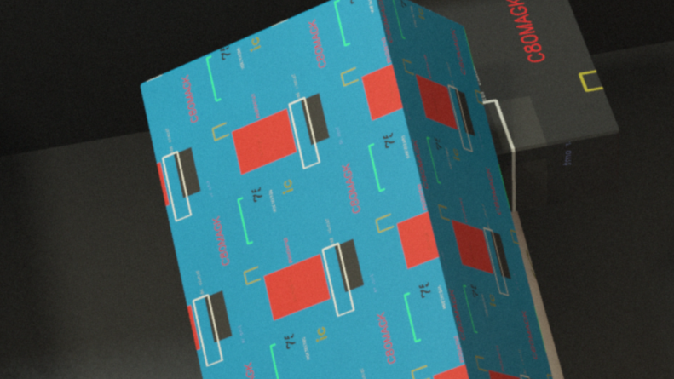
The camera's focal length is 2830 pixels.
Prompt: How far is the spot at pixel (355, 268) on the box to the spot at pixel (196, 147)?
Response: 7.6 centimetres

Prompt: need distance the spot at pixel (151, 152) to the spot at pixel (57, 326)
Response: 8.4 centimetres

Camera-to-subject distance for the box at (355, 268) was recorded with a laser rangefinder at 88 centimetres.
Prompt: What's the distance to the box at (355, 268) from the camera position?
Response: 88 centimetres

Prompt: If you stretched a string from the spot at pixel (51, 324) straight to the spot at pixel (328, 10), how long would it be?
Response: 19.6 centimetres

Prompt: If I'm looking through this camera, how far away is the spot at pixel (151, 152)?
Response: 107.2 centimetres

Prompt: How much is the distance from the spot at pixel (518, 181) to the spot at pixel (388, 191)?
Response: 9.2 centimetres

